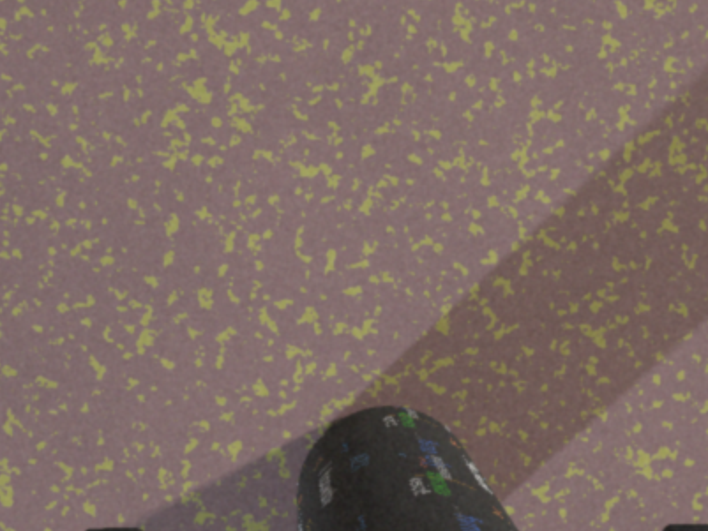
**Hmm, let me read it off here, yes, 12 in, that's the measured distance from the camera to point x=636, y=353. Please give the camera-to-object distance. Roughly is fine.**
12 in.

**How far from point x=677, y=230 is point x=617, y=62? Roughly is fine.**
2 in.

